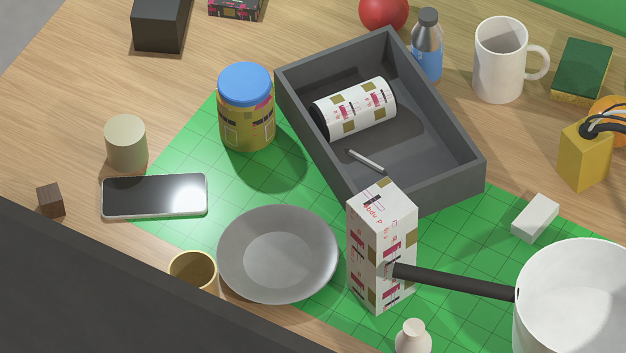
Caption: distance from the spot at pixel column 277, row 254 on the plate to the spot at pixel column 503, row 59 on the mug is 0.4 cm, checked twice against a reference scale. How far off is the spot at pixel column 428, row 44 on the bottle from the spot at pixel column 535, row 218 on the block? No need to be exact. 0.3 meters
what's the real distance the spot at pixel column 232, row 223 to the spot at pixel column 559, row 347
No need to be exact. 0.5 meters
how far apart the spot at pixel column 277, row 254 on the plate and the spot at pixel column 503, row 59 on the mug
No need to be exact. 0.4 cm can't be right. It looks like about 0.4 meters.
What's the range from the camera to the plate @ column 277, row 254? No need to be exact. 2.8 meters
